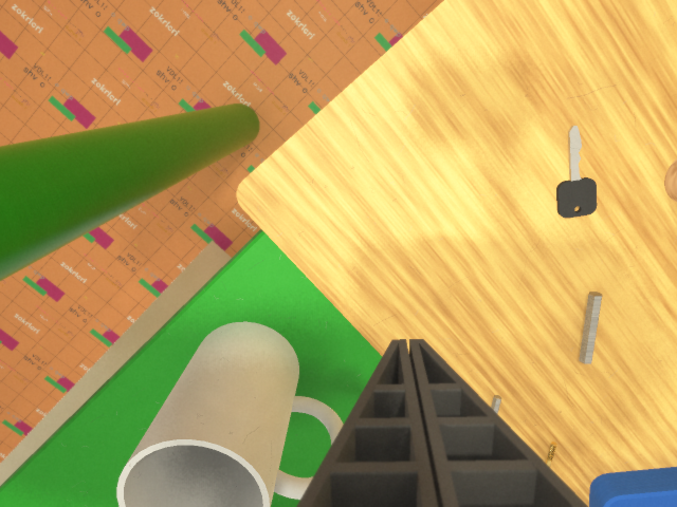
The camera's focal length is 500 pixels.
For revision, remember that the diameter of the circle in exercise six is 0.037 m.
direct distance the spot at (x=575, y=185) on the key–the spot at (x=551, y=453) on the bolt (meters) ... 0.192
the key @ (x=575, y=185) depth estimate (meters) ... 0.285
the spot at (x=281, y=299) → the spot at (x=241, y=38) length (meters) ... 0.892
